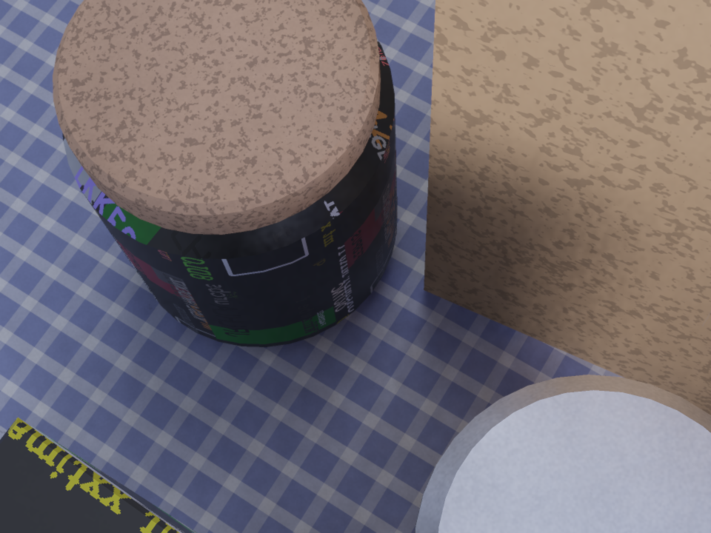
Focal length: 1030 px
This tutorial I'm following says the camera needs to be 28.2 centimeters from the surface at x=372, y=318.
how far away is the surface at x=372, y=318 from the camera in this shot 32.1 centimeters
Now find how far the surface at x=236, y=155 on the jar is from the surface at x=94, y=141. 3.3 centimeters
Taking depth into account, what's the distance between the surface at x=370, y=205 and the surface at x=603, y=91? 9.1 centimeters
